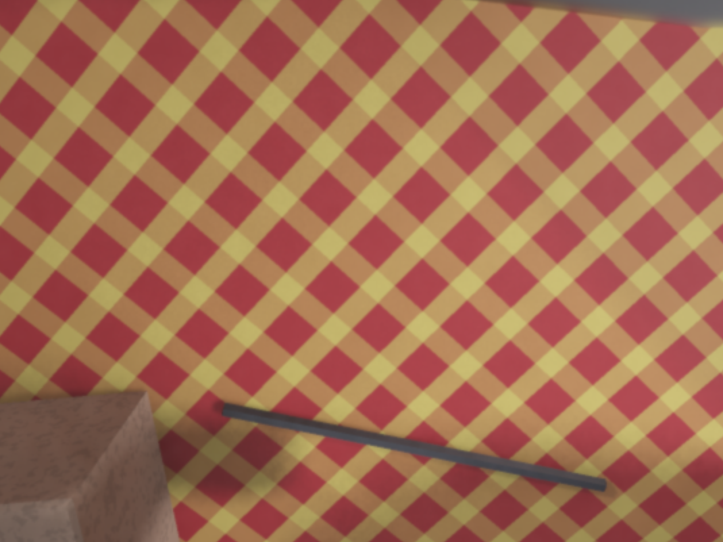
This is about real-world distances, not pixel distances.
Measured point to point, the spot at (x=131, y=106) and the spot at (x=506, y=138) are 6.9 centimetres apart.
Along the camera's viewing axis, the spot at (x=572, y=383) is 13.9 centimetres out.
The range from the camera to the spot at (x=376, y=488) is 14.7 centimetres.
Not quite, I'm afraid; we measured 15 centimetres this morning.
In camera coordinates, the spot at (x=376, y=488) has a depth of 15 centimetres.
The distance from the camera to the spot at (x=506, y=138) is 12.8 centimetres.
